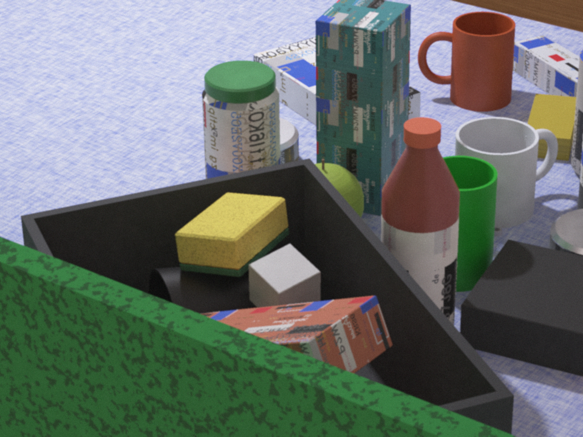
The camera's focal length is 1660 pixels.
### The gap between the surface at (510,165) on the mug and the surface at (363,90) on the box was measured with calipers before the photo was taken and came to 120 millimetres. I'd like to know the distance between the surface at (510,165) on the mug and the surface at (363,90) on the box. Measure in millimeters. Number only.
120

